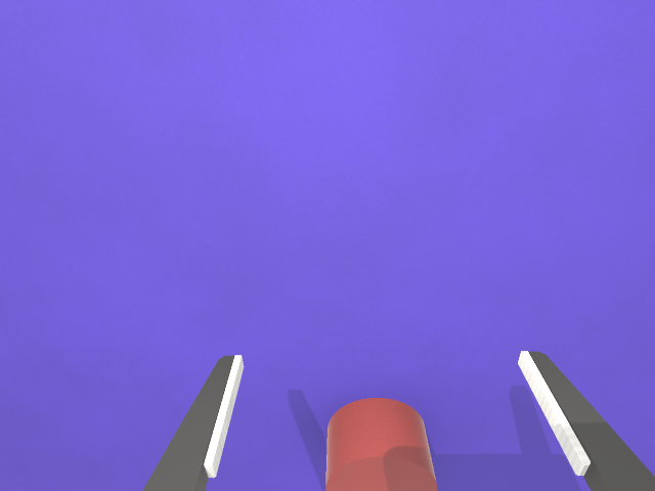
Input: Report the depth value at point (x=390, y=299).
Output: I'd estimate 0.125 m.
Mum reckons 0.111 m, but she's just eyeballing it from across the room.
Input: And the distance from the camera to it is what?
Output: It's about 0.125 m away.
